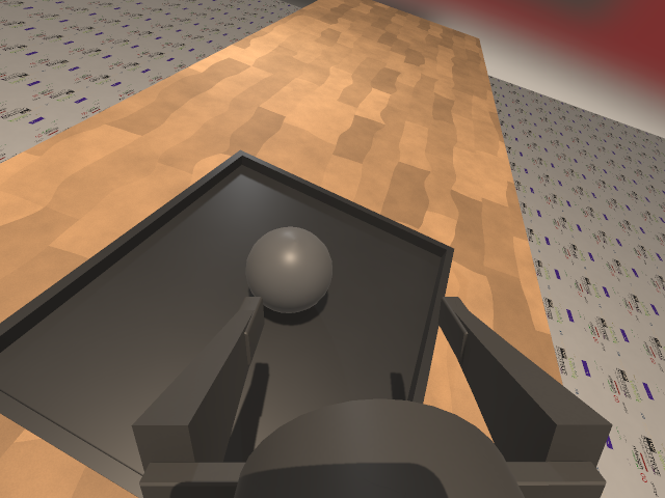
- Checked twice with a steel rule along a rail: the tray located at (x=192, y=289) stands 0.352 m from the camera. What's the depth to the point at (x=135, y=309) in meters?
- About 0.323 m.
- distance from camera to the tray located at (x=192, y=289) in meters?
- 0.352 m.
